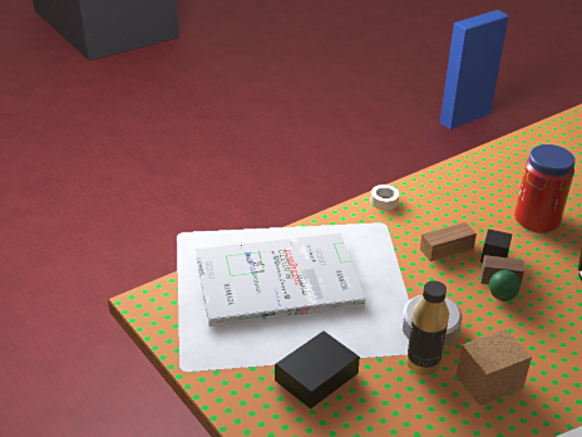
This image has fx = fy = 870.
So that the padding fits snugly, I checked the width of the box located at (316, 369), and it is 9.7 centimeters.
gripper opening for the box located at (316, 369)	9.7 centimeters
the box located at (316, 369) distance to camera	115.1 centimeters
